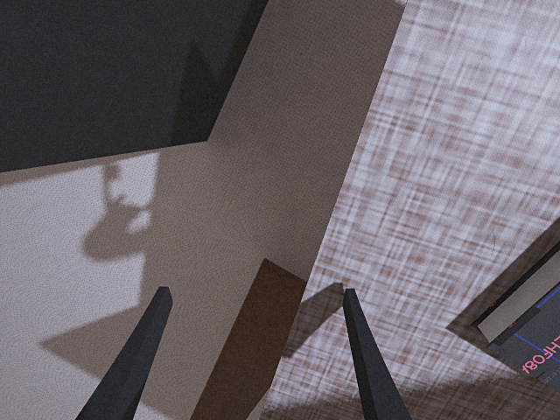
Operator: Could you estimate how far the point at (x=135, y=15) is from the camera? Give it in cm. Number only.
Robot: 39.5
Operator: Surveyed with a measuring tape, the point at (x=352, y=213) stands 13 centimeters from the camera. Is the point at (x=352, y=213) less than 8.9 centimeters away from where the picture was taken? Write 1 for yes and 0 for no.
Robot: 0
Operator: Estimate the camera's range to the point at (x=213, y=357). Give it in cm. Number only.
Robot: 119.3
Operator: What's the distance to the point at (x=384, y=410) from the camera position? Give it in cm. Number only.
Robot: 9.1
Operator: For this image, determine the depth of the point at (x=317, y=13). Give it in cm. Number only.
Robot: 78.5
